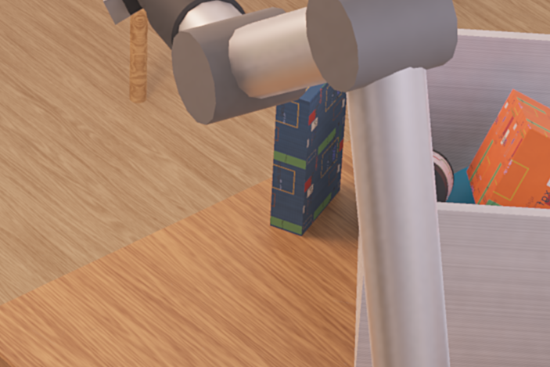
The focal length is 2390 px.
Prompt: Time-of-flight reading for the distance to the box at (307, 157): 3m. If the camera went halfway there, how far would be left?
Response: 1.5m

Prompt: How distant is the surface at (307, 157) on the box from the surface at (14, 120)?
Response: 1.87m

